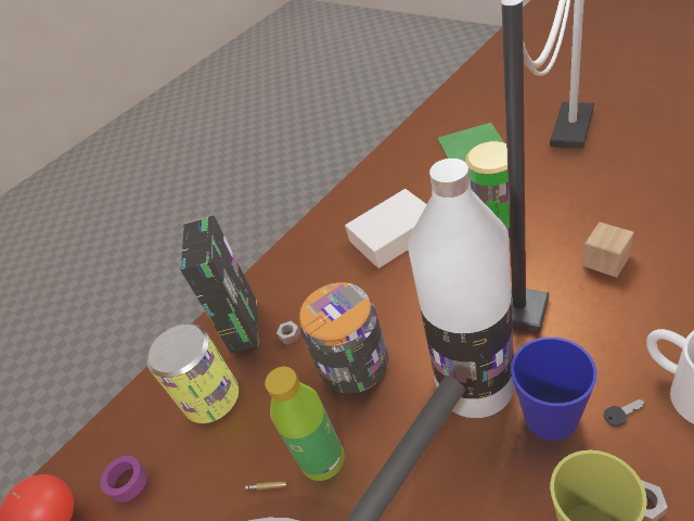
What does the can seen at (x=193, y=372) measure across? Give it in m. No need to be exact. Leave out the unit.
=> 0.07
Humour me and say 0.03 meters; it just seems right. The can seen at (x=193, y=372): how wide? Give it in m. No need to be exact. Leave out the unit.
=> 0.07
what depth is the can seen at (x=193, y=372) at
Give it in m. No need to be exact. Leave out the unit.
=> 0.67
